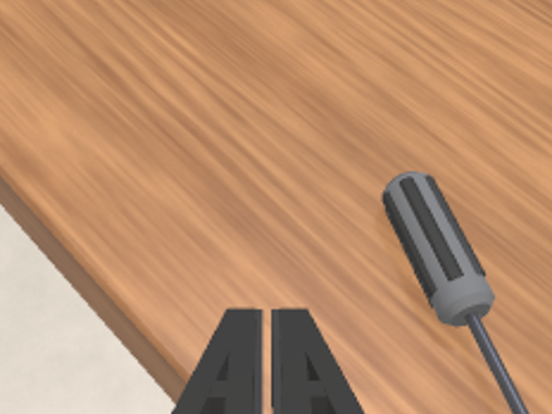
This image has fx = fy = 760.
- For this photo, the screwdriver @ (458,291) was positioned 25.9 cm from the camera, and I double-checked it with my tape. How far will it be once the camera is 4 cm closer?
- 21.9 cm
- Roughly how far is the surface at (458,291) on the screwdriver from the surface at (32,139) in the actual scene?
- 17.6 cm
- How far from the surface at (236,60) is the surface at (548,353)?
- 18.3 cm
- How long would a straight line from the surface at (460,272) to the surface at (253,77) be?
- 13.6 cm
